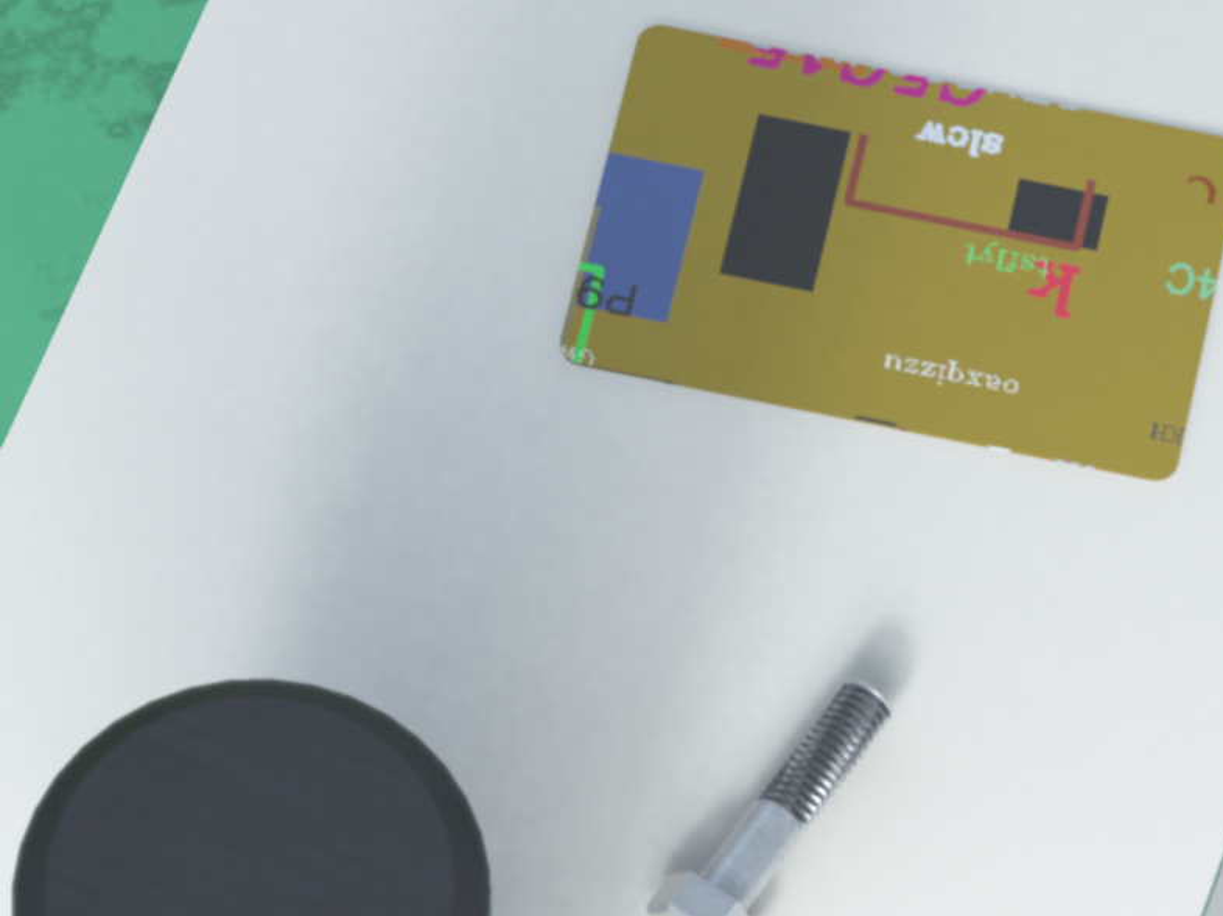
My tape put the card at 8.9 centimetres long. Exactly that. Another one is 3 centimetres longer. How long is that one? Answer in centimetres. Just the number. 11.9
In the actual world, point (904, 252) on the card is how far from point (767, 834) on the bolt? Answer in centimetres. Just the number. 9.6
